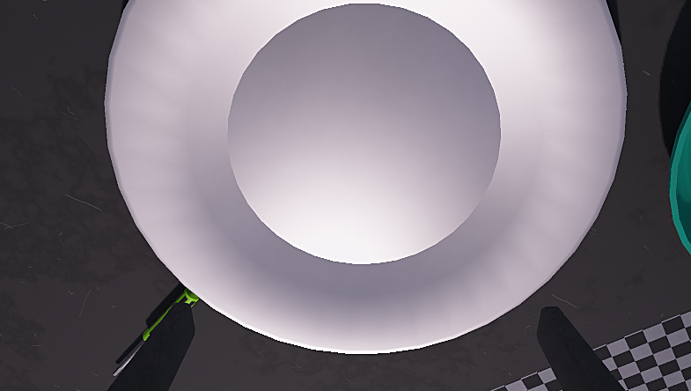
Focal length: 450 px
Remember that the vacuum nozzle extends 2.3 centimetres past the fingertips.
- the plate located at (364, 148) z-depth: 24.9 centimetres
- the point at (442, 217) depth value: 26.7 centimetres
